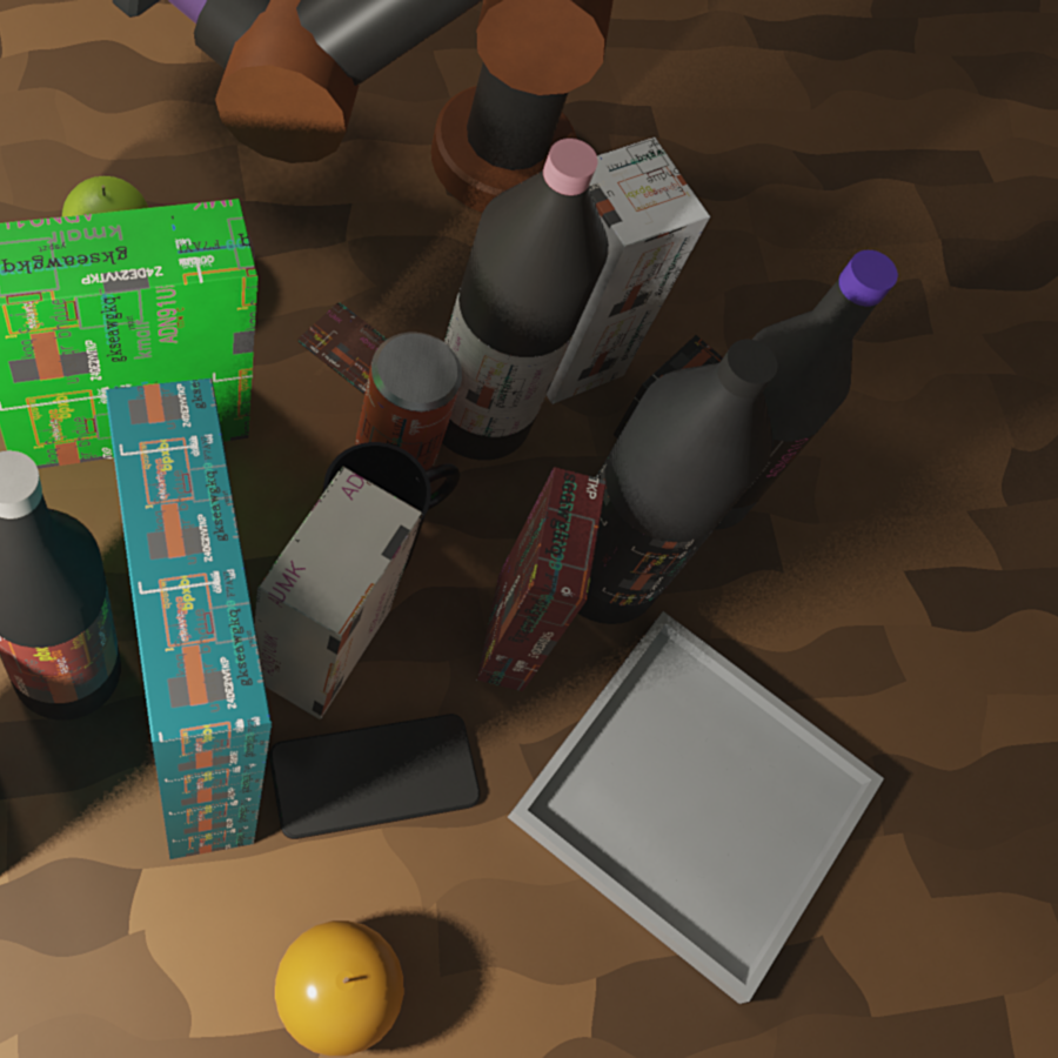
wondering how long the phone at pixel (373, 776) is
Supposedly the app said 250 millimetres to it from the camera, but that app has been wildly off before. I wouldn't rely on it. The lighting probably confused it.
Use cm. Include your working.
Depth: about 92.4 cm
Edge pixels: (276, 792), (473, 759)
Size in pixels = sqrt((473 - 276)^2 + (792 - 759)^2) = 200 px
Focal length: about 1310 px
True size = depth * size in pixels / focal length = 92.4 * 200 / 1310 = 14.1 cm
